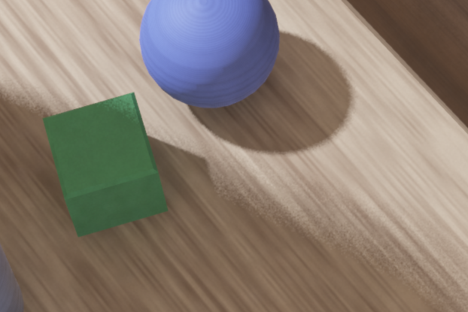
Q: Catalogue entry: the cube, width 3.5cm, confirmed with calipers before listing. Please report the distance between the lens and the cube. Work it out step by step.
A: Real size = 3.5 cm (from the question)
Opposite edges: (59, 178), (151, 151)
Size in pixels = √((151 - 59)² + (178 - 151)²) = 96 px
Focal length ≈ 1980 px
Distance = focal length · real size / size in pixels = 1980 · 3.5 / 96 = 72.2 cm
